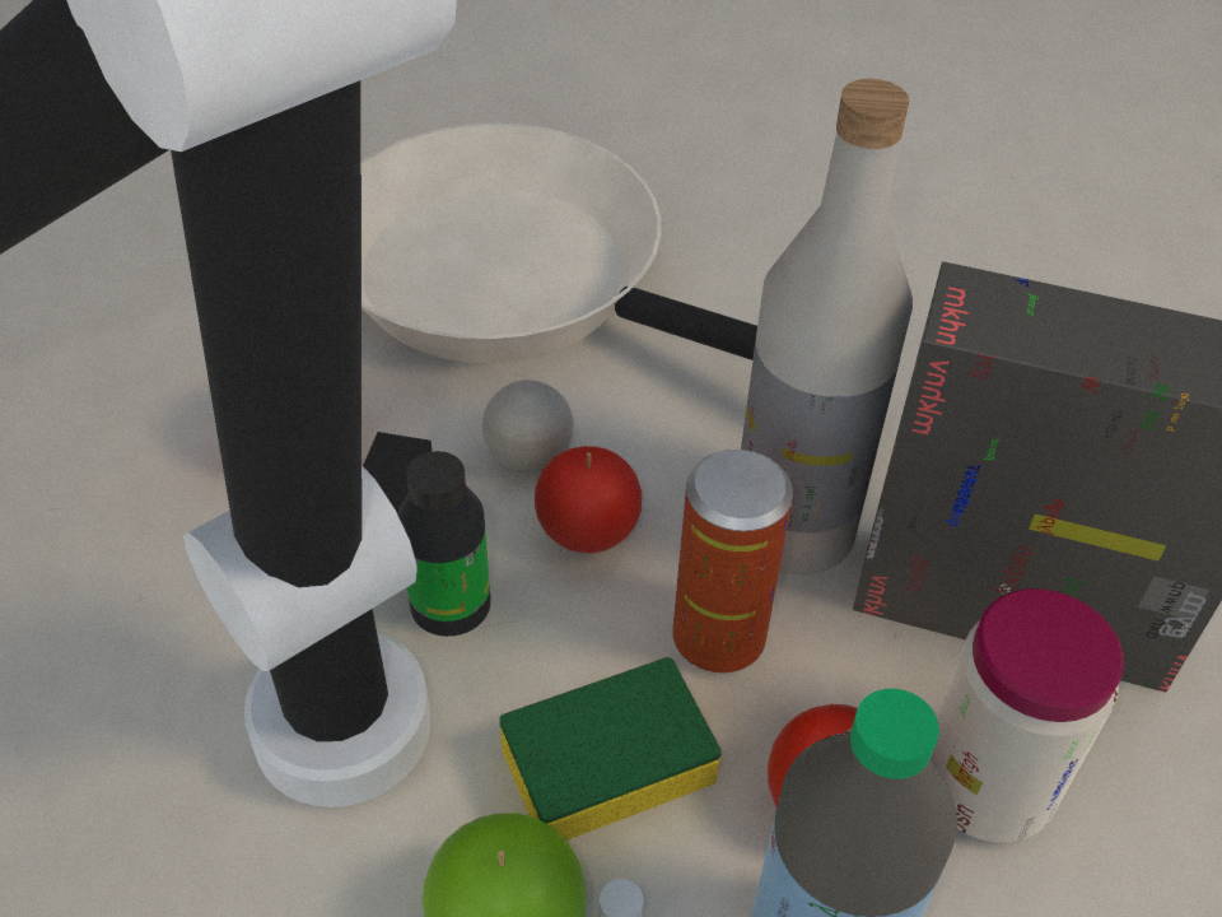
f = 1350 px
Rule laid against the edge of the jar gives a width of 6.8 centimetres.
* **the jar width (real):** 6.8 centimetres
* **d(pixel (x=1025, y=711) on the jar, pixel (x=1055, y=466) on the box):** 12.6 centimetres
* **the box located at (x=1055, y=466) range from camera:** 65.7 centimetres
